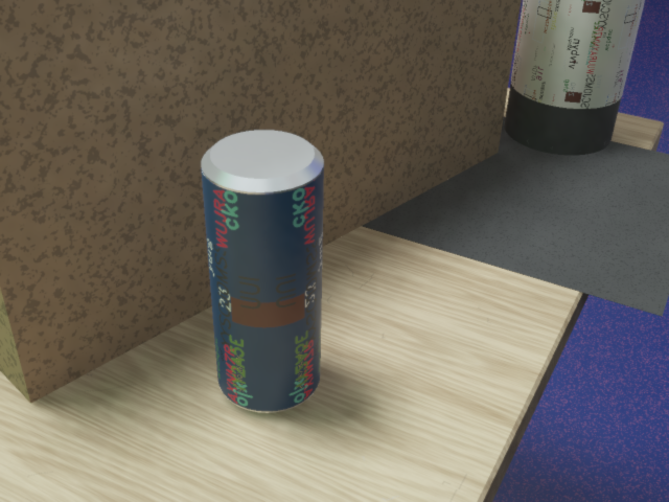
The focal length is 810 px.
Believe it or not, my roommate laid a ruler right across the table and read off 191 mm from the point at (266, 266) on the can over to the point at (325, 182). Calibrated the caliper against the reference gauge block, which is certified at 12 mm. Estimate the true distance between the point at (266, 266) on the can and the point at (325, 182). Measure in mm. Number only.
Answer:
191
